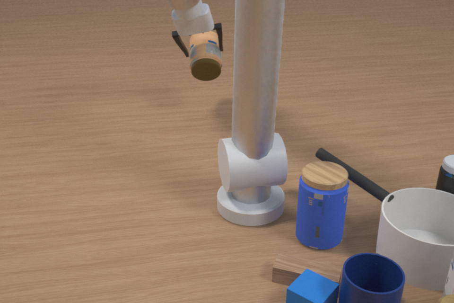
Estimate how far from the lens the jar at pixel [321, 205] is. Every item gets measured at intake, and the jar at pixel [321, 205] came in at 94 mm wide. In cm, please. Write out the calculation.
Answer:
Physical size ≈ 9.4 cm, as given
Edges: (297, 202), (345, 208)
Size in the image = √((345 - 297)² + (208 - 202)²) = 48 px
Focal length ≈ 520 px
Distance = focal length · physical size / size in the image = 520 · 9.4 / 48 = 101.8 cm
